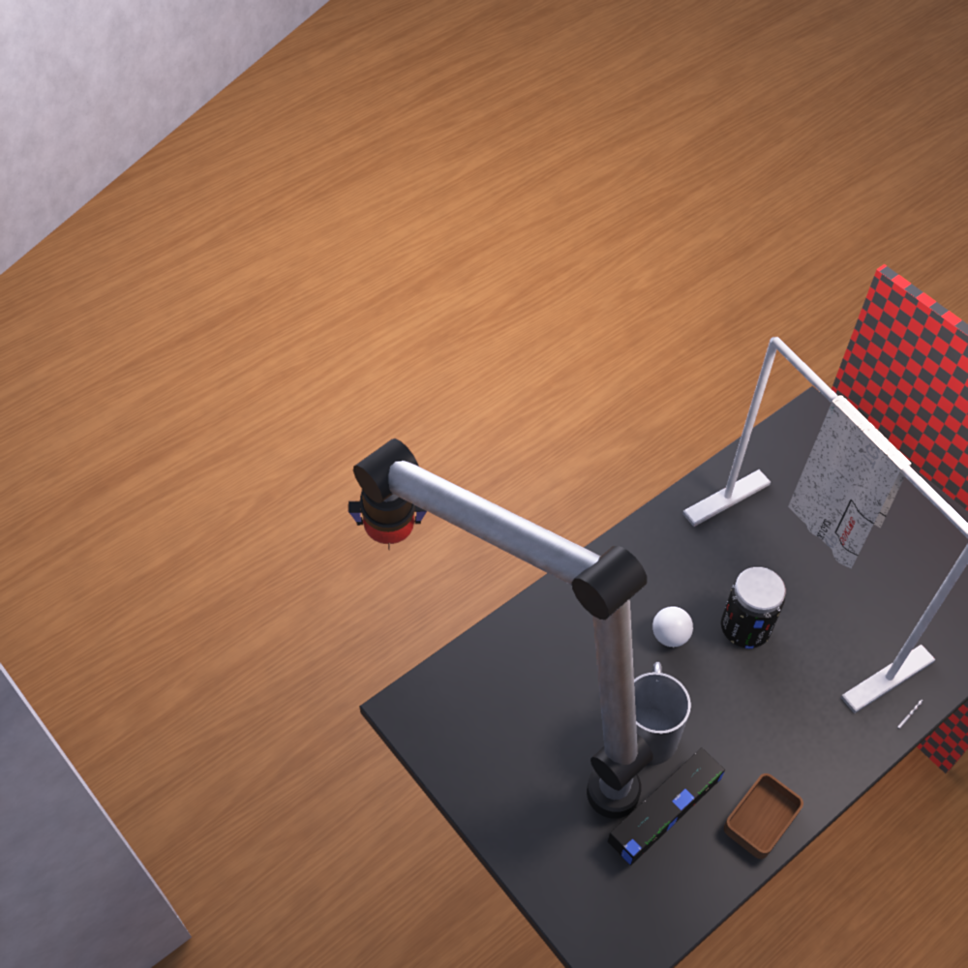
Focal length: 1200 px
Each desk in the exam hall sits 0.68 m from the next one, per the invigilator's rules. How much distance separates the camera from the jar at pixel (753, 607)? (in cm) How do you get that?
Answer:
True size ≈ 7.5 cm
Edges: (729, 597), (777, 617)
Size in the image = √((777 − 729)² + (617 − 597)²) = 52 px
Depth = focal length × true size ÷ size in the image = 1200 × 7.5 ÷ 52 = 173.1 cm
